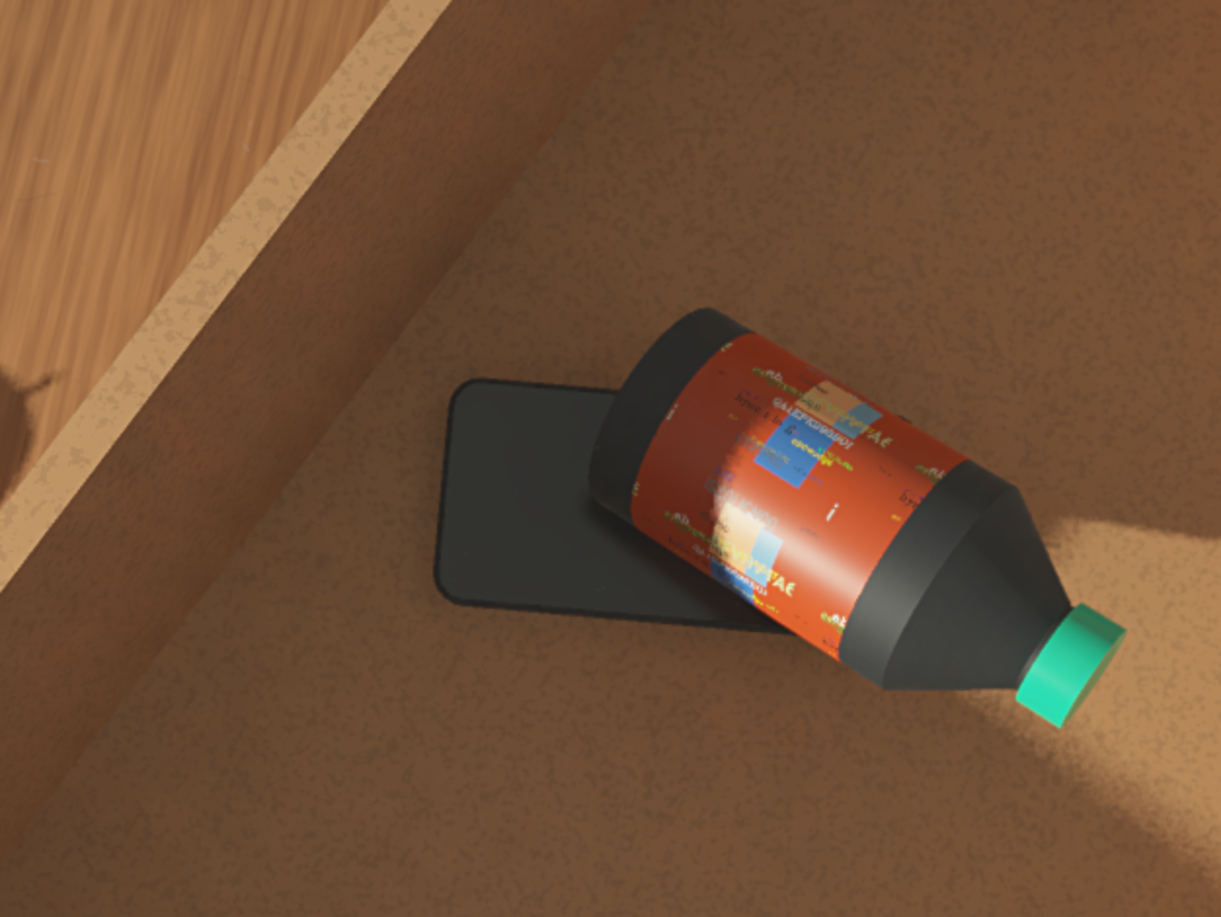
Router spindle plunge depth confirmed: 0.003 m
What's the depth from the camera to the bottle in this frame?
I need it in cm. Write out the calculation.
Actual span ≈ 14.1 cm
Opposite edges: (628, 379), (1094, 682)
Span in pixels = √((1094 - 628)² + (682 - 379)²) = 556 px
Focal length ≈ 1720 px
Distance from the camera = focal length · actual span / span in pixels = 1720 · 14.1 / 556 = 43.6 cm
